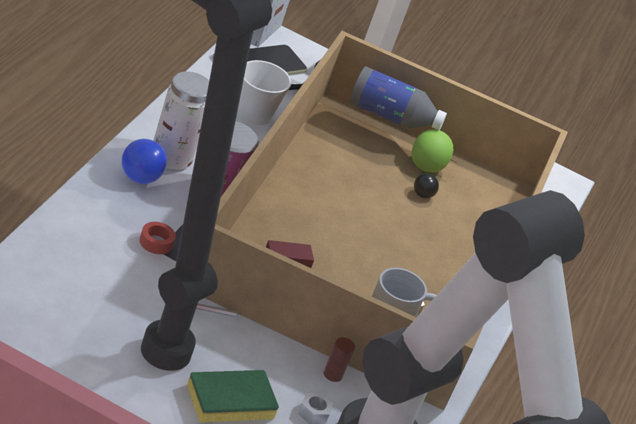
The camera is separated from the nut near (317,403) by 2.26 m.
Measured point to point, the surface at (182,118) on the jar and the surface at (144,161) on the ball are 0.09 m apart.
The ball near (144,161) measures 0.07 m across.
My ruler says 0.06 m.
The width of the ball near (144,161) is 0.06 m.
